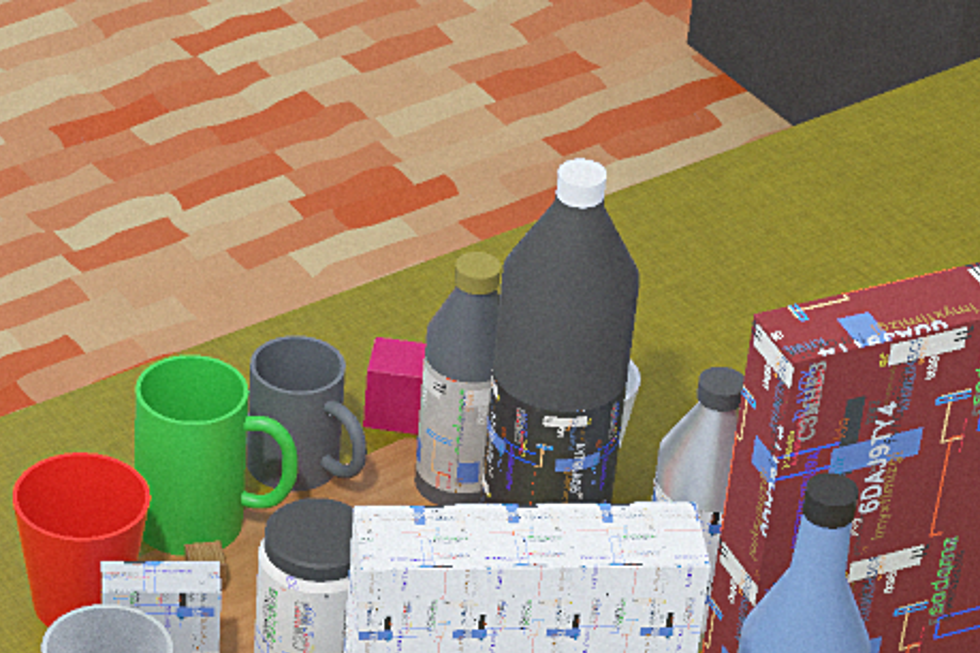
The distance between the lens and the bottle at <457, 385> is 256 cm.
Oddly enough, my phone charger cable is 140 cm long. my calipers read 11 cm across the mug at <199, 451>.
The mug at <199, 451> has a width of 11 cm.
